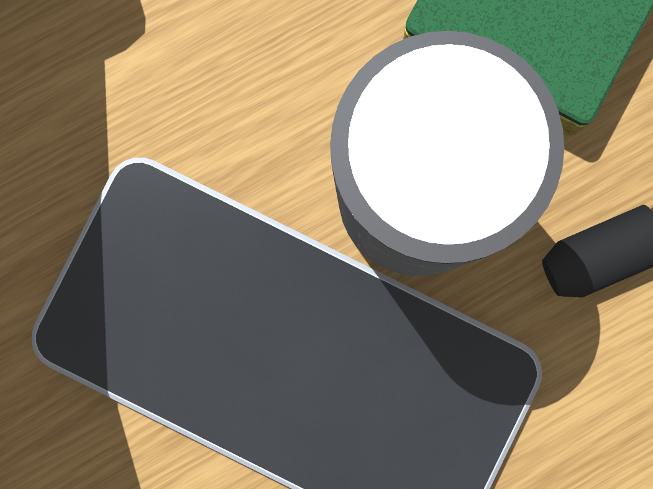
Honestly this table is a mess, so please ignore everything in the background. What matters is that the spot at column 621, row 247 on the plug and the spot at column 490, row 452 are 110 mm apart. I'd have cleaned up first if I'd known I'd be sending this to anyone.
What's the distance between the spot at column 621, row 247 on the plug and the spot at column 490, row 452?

110 mm

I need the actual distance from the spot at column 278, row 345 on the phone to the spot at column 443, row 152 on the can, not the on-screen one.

197 mm

